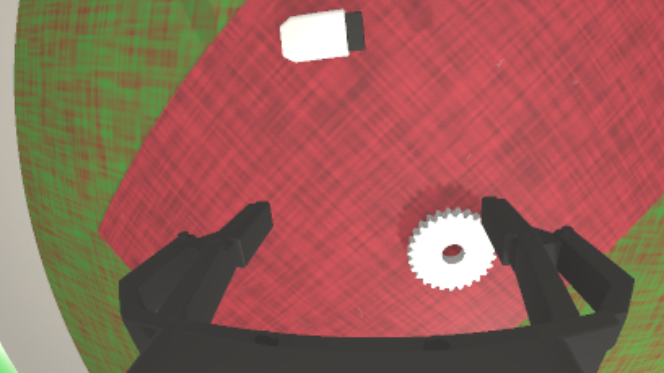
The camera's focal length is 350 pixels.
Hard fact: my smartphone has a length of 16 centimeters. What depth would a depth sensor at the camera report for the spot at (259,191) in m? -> ~0.204 m.
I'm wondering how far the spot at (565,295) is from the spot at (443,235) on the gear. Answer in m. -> ~0.115 m.
